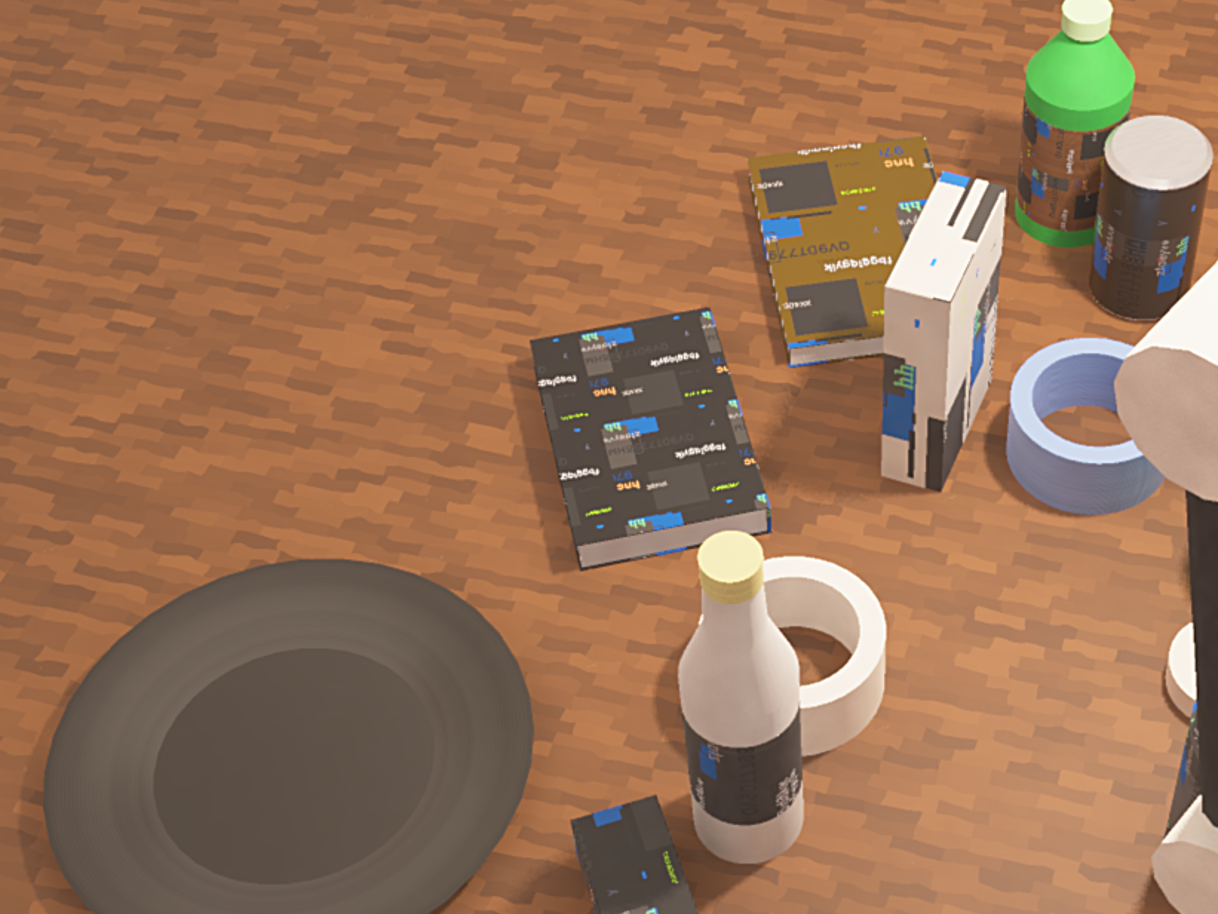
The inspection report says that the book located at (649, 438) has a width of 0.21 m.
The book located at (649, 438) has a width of 0.21 m.
